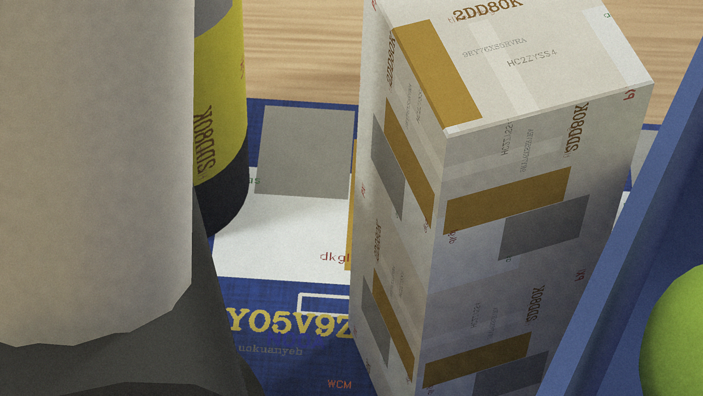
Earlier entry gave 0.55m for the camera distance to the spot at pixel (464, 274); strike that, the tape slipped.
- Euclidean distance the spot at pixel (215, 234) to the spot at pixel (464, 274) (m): 0.189
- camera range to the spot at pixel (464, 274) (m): 0.478
